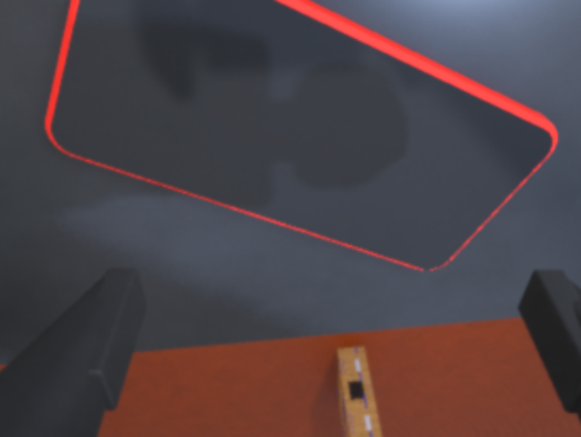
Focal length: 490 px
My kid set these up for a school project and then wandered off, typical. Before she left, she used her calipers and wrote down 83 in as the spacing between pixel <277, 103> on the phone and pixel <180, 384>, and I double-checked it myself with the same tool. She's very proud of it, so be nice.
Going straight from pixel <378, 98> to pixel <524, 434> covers 113.7 in.
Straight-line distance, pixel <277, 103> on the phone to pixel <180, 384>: 83 in.
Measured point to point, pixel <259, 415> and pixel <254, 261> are 88.8 in apart.
